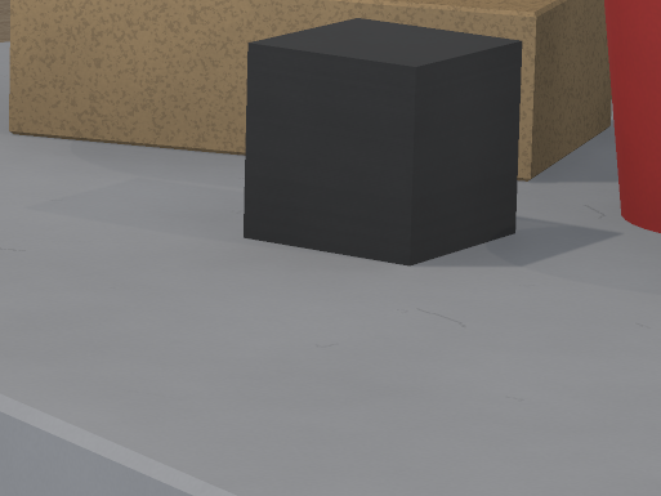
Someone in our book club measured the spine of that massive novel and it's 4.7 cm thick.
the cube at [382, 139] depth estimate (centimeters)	90.8
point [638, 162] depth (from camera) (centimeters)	94.4
